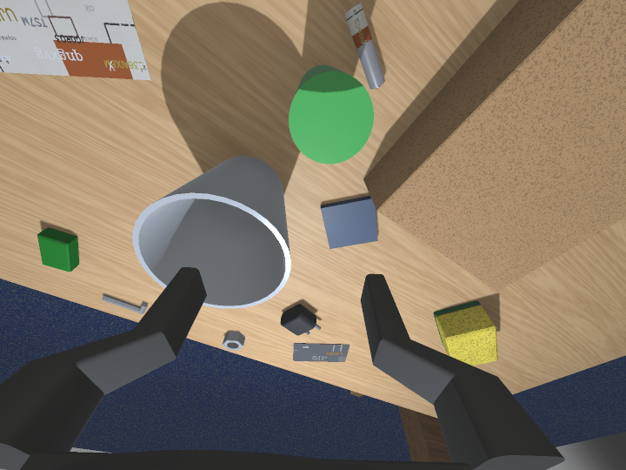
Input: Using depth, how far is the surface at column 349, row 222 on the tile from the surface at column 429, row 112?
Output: 0.105 meters
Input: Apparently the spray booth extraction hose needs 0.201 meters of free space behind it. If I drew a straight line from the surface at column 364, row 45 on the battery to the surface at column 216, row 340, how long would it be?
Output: 0.388 meters
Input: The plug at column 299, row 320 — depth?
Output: 0.295 meters
